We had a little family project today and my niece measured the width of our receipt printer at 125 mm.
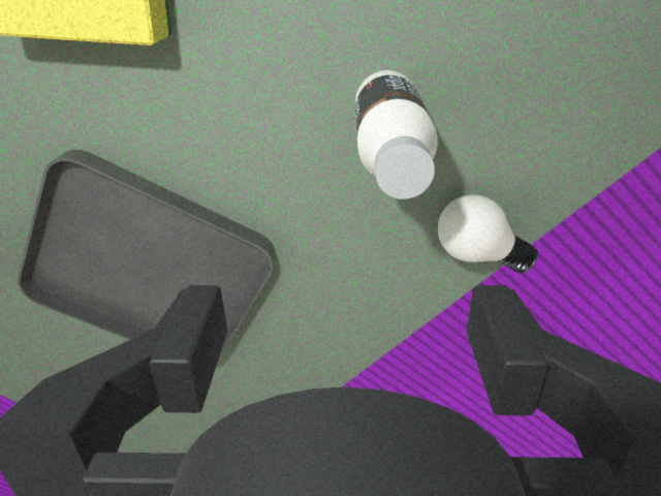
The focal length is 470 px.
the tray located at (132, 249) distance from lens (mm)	427
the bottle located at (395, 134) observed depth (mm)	251
